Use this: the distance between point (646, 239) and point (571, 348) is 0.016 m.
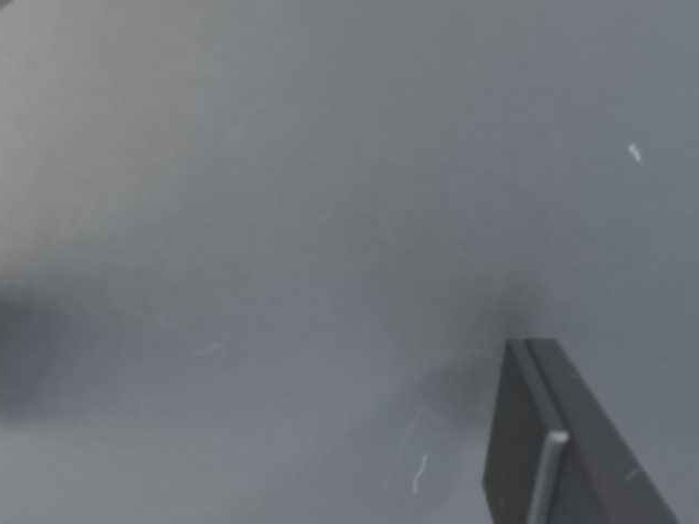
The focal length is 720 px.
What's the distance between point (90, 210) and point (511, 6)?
0.05 m.

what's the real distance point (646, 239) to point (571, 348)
0.016 m.

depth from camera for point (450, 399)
0.093 m.

